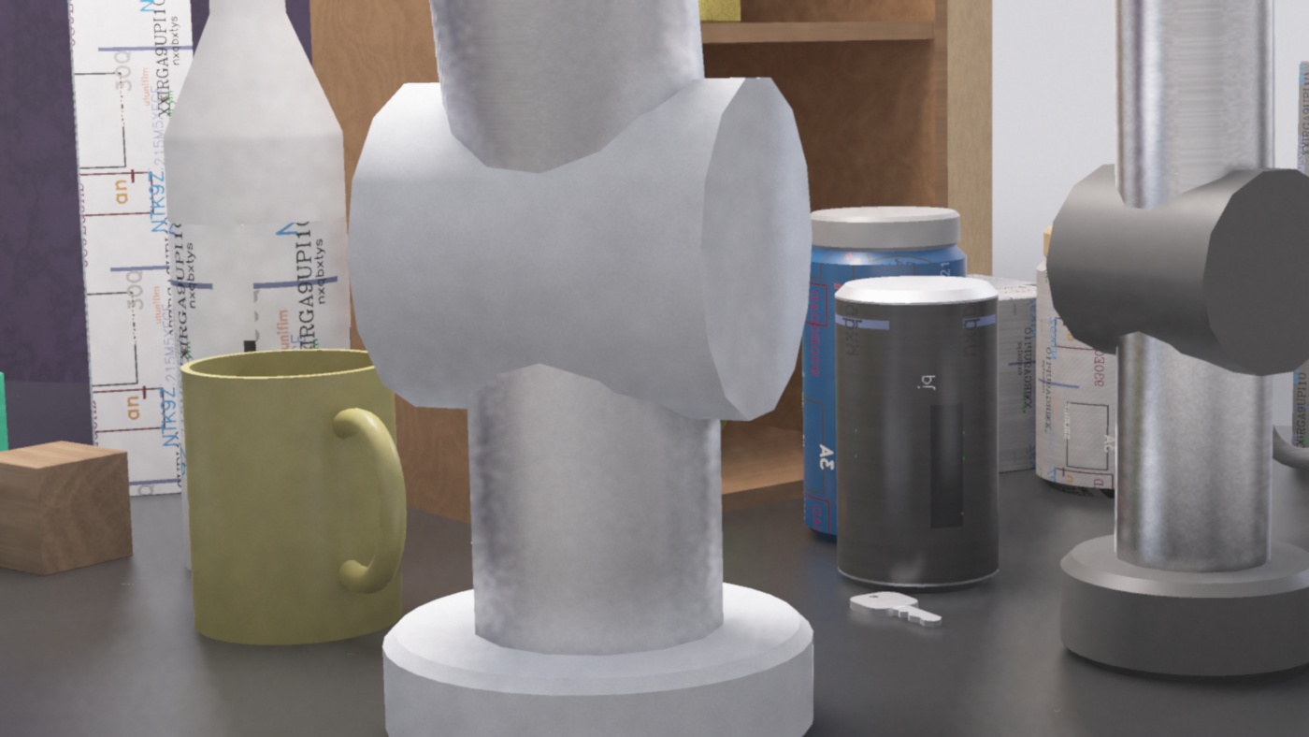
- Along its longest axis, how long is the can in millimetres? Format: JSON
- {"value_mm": 127}
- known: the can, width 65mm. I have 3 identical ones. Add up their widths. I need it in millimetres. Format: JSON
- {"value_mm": 195}
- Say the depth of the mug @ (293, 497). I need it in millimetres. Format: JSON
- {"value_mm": 827}
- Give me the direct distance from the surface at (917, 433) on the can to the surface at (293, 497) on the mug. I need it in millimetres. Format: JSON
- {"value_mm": 246}
